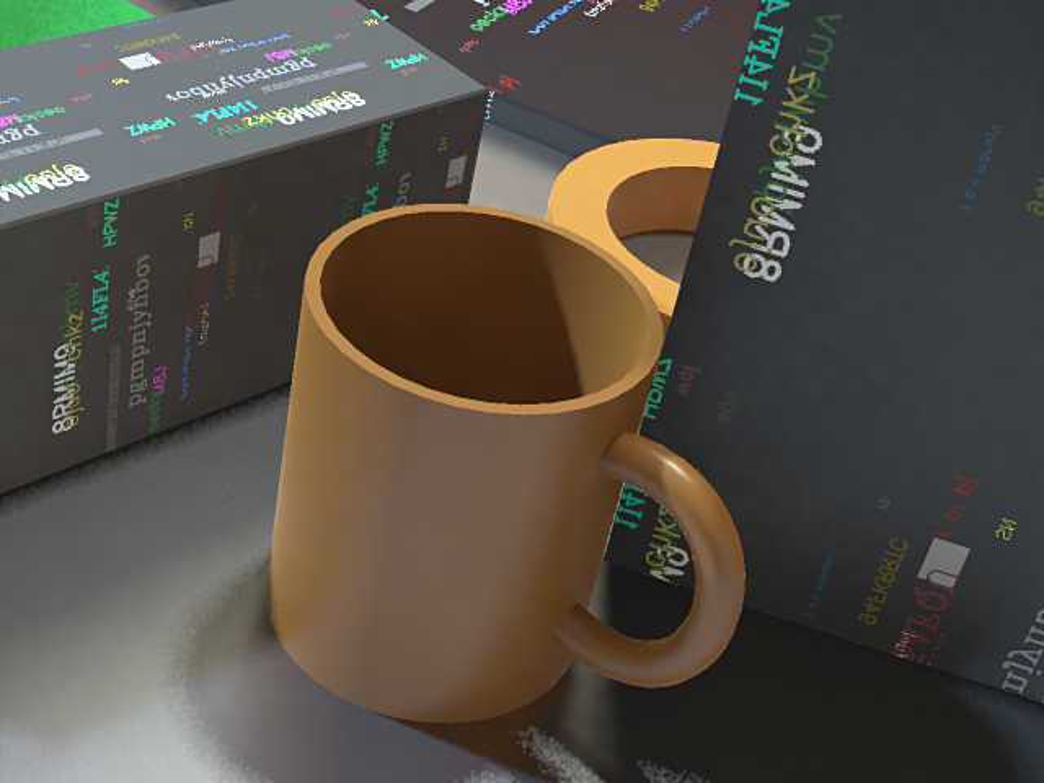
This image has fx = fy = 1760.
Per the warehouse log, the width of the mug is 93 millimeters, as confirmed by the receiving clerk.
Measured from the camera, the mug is 346 millimeters away.
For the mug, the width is 93 millimeters.
